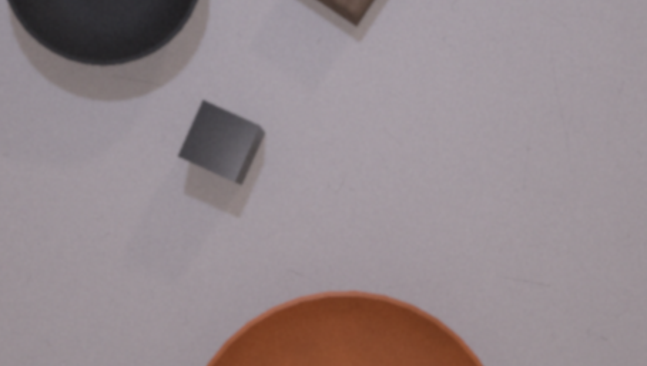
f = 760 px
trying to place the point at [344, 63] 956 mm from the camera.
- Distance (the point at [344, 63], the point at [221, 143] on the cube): 97 mm
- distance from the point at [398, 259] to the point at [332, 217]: 50 mm
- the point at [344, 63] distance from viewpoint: 489 mm
